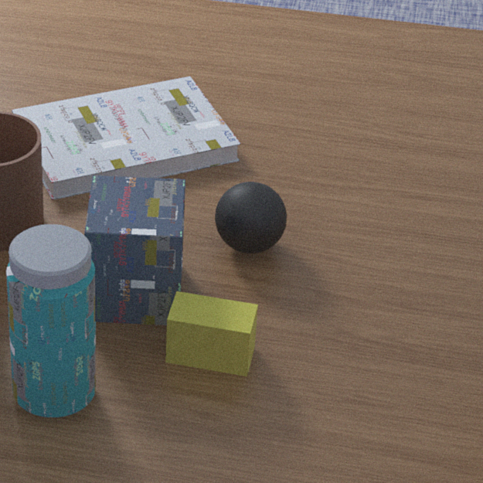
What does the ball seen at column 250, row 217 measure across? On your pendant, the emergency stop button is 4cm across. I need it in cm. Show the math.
Depth ≈ 118.2 cm
Edges: (215, 217), (286, 217)
Span in pixels = 286 − 215 = 71 px
Focal length ≈ 1480 px
True span = depth × span in pixels / focal length = 118.2 × 71 / 1480 = 5.7 cm
